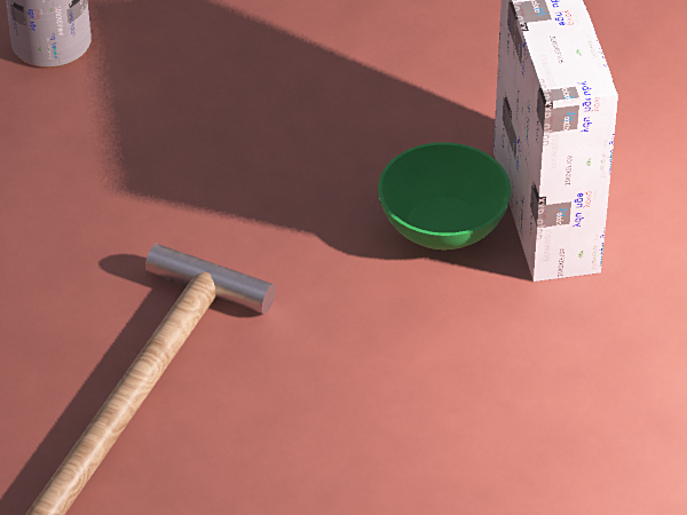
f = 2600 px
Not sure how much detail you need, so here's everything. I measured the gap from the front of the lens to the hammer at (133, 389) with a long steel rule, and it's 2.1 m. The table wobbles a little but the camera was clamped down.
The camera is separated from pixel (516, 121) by 2.19 m.
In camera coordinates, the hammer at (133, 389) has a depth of 2.1 m.
